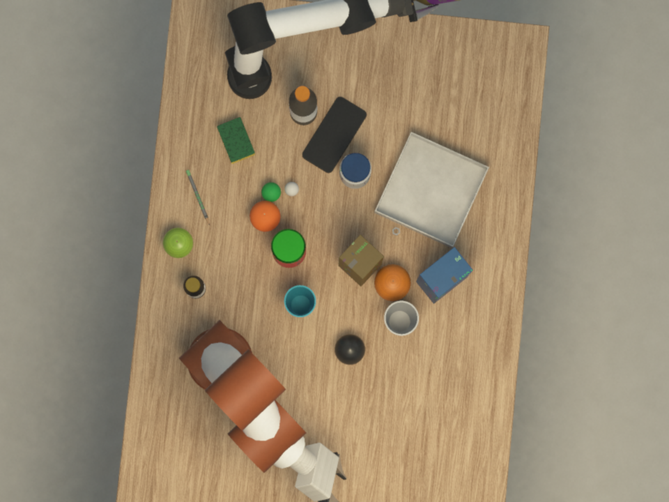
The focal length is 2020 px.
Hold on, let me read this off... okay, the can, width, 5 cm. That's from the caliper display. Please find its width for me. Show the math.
Physical span = 5.0 cm (your figure)
No estimate is needed, so the answer is 5.0 cm.
